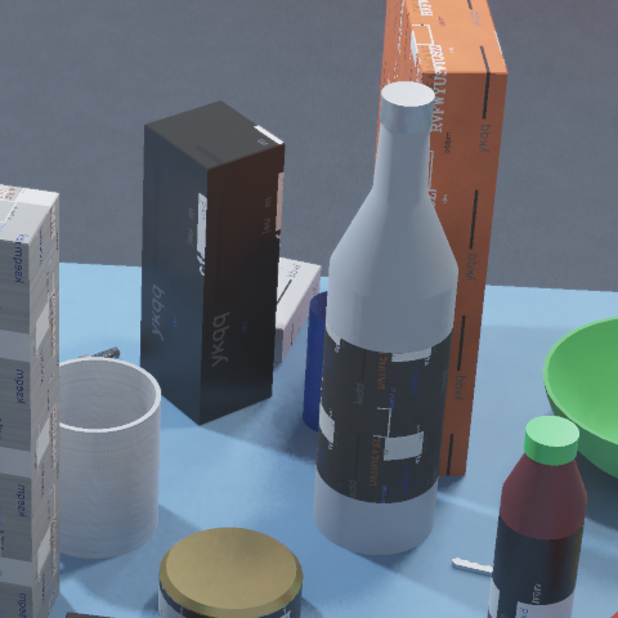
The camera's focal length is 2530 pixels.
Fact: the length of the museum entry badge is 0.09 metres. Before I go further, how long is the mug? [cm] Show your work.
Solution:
Depth ~ 155.7 cm
Edges: (110, 358), (110, 556)
Size in pixels = 556 - 358 = 198 px
Actual size = depth * size in pixels / focal length = 155.7 * 198 / 2530 = 12.2 cm
